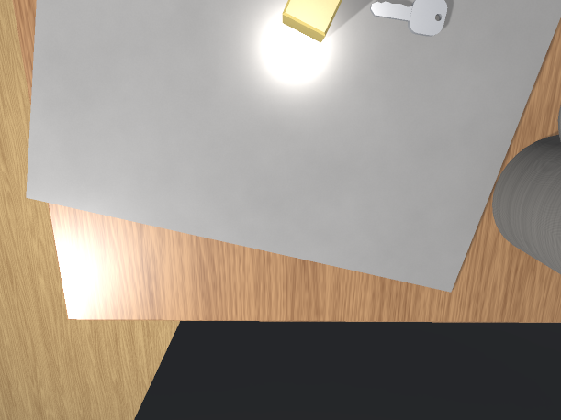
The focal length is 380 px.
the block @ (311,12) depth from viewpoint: 0.2 meters.
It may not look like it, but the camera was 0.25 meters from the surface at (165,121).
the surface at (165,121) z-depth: 0.25 meters.
